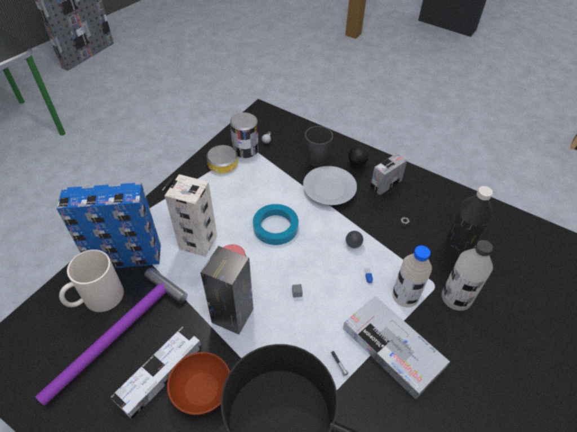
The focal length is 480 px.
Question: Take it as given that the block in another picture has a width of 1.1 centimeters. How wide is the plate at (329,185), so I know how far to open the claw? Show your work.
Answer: Distance from the camera ~ 128.8 cm
Edge pixels: (303, 185), (356, 185)
Apparent span = 356 - 303 = 53 px
Physical span = distance from the camera * apparent span / focal length = 128.8 * 53 / 480 = 14.2 cm
